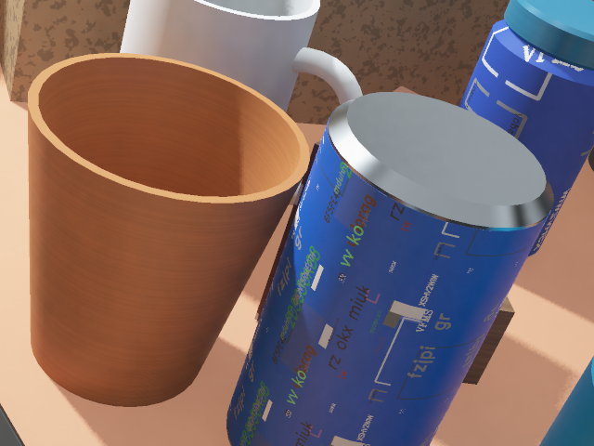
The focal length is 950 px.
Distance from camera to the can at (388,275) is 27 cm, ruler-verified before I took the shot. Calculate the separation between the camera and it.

The depth is 27 cm.

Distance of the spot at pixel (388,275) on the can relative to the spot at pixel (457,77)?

I get 34.8 cm.

